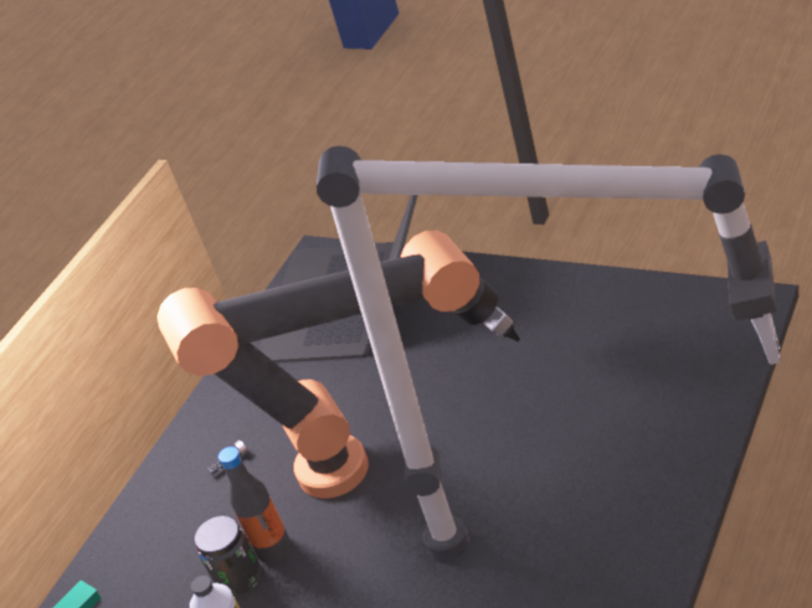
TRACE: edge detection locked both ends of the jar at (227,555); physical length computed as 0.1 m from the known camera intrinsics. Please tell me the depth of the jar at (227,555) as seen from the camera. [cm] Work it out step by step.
Physical size ≈ 10.0 cm (given)
Edges: (210, 520), (244, 590)
Size in the image = √((244 − 210)² + (590 − 520)²) = 78 px
Focal length ≈ 1360 px
Depth = focal length × physical size / size in the image = 1360 × 10.0 / 78 = 174.4 cm
